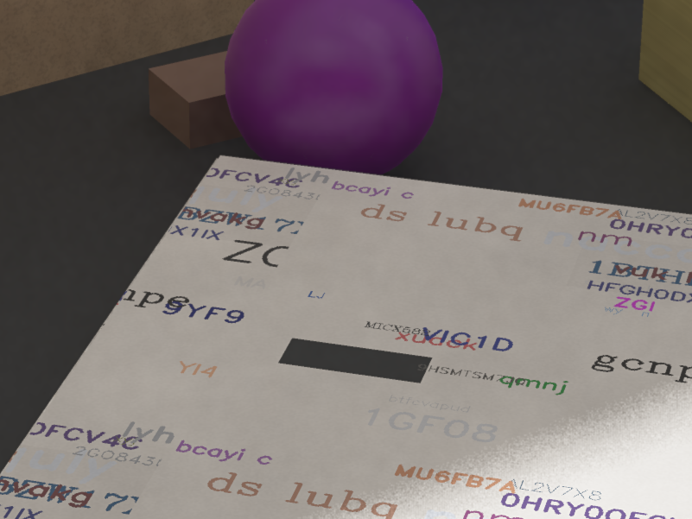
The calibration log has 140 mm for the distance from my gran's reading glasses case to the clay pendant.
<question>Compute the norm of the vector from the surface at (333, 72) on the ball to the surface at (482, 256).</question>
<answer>70 mm</answer>
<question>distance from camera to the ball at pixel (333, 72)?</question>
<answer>700 mm</answer>
